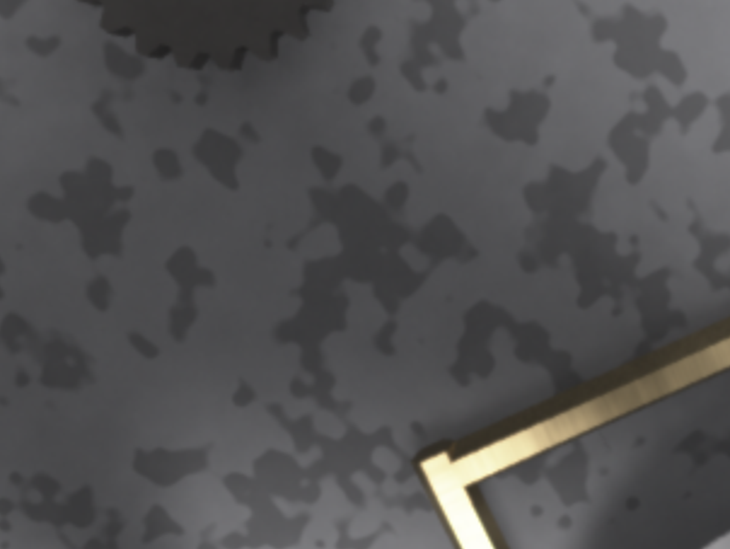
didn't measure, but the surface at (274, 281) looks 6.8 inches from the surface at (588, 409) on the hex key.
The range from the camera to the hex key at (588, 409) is 5.1 inches.
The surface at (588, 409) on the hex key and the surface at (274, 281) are 1.8 inches apart.
